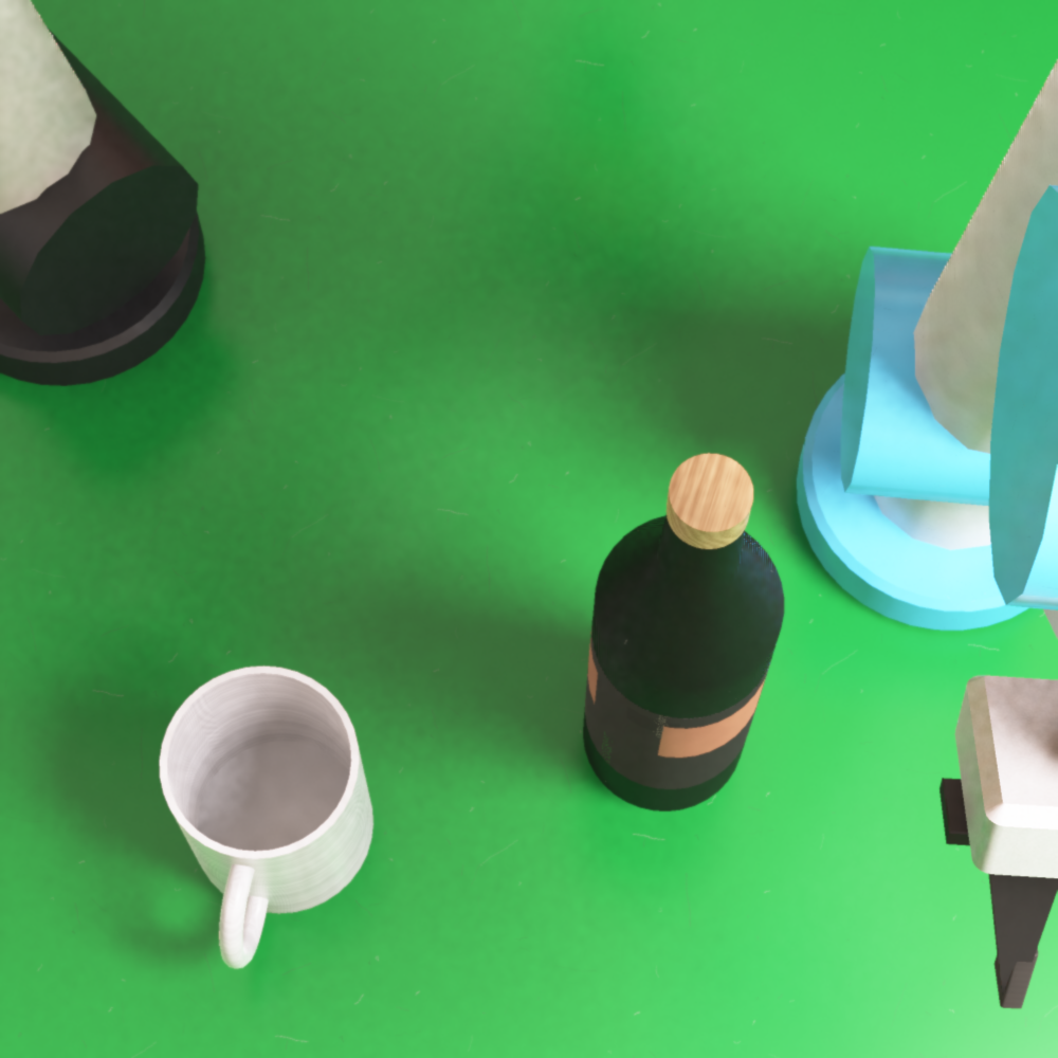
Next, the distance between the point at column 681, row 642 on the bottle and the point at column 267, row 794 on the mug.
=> 27.5 centimetres
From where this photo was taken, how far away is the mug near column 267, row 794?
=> 110.7 centimetres
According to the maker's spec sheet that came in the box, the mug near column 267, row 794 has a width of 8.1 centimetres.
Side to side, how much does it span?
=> 8.1 centimetres
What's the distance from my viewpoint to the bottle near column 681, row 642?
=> 94 centimetres
